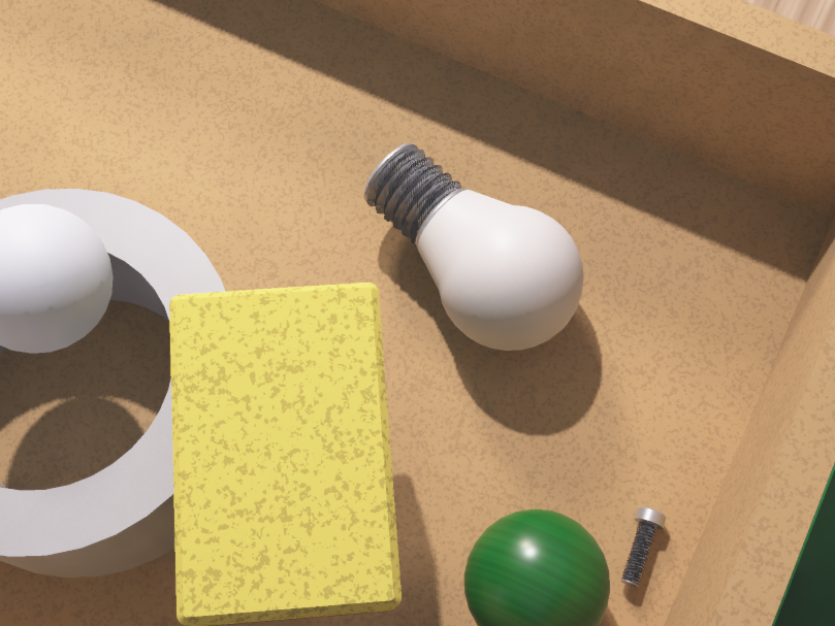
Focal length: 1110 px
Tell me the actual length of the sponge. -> approximately 85 mm
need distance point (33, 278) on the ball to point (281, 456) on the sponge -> approximately 84 mm
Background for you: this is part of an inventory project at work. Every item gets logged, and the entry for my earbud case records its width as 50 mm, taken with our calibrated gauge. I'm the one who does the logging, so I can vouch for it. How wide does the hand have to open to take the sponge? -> approximately 55 mm
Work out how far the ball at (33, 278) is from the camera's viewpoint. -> approximately 298 mm
